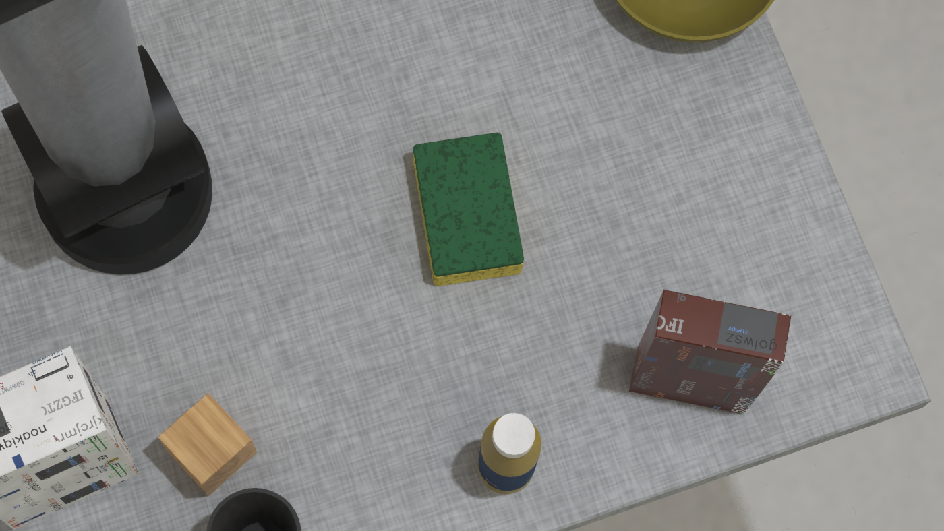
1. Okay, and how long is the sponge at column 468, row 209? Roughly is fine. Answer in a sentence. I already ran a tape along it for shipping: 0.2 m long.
No need to estimate: it's 0.2 m.
